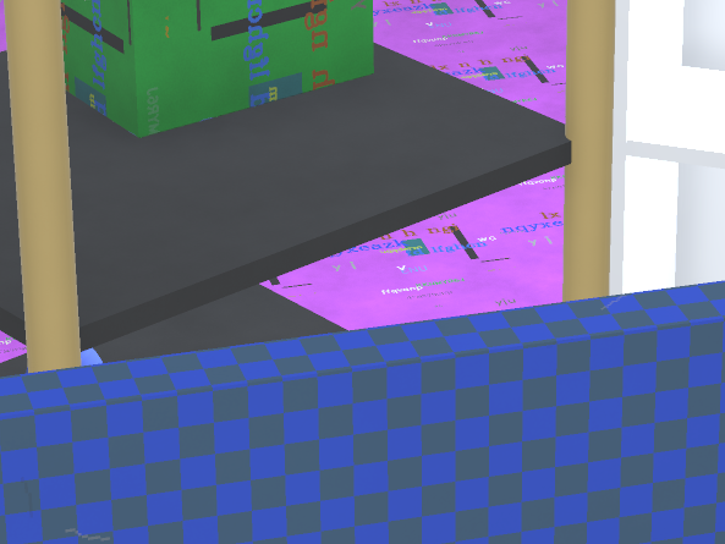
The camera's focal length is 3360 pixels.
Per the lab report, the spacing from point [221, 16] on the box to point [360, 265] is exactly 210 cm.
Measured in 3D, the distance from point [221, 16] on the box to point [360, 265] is 210 cm.
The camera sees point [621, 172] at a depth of 302.4 cm.
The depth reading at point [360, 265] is 353.1 cm.
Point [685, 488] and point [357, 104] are 61.3 cm apart.
